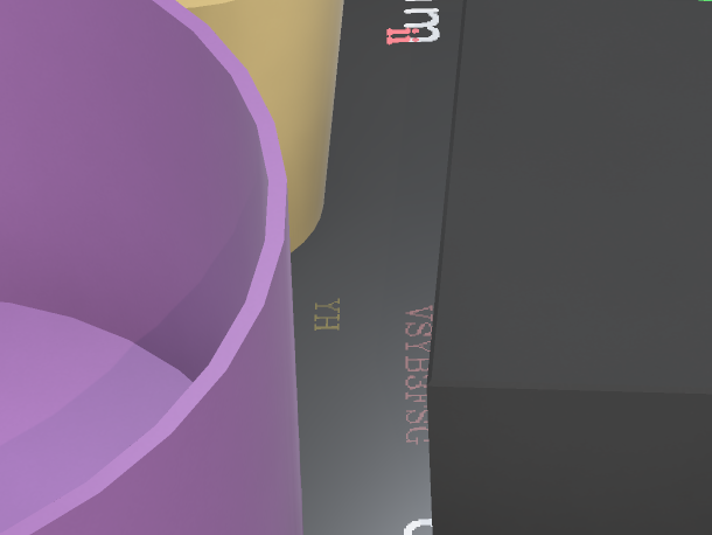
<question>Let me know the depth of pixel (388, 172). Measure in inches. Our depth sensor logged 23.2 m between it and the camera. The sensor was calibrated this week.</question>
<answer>It looks closer to 23.2 in, so I'd double-check that 23.2 m.</answer>
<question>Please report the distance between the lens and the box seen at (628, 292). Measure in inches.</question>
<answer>approximately 19.1 in</answer>
